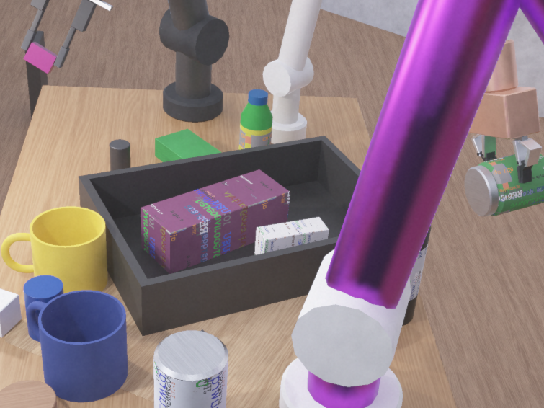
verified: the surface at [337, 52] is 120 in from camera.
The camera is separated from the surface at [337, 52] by 120 in.
